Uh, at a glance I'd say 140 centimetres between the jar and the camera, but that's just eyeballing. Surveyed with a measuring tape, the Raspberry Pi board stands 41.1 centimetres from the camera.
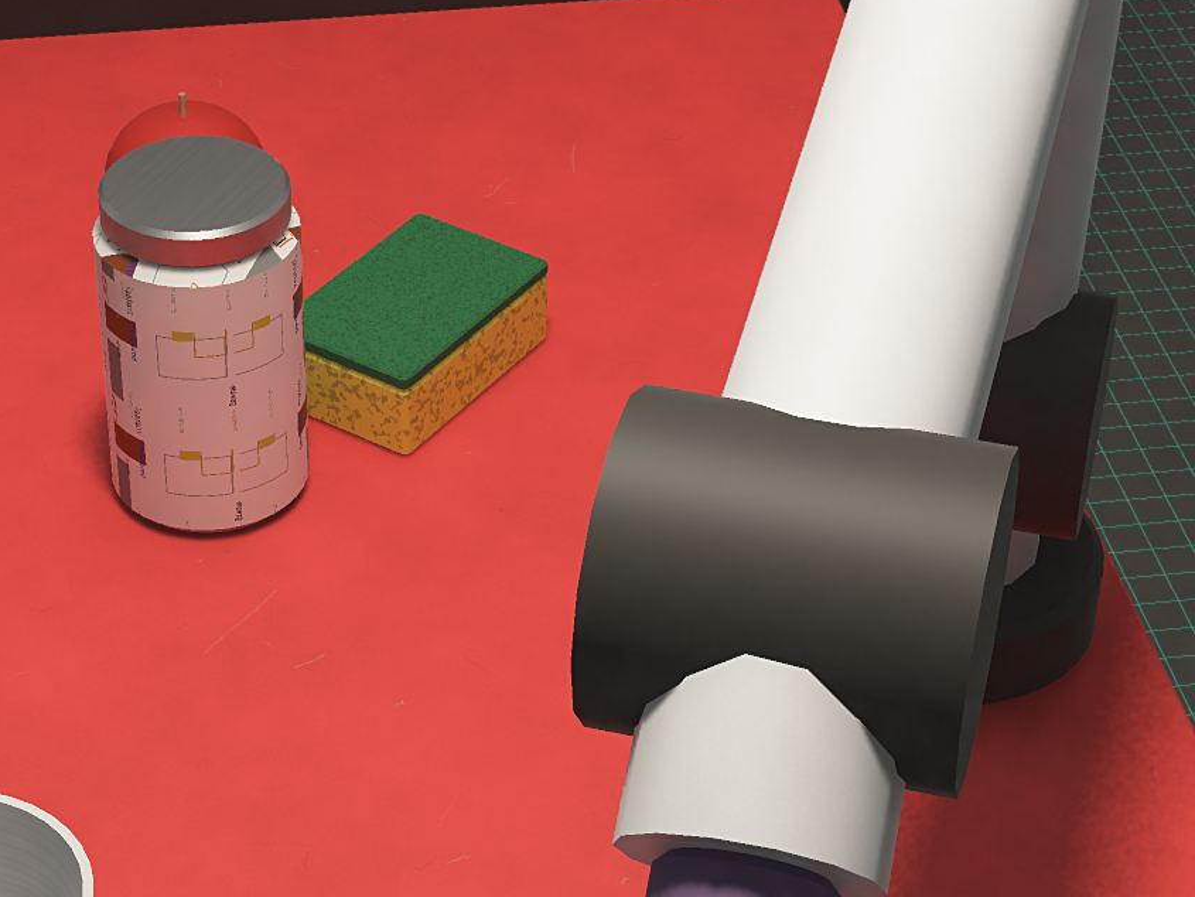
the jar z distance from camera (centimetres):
112.6
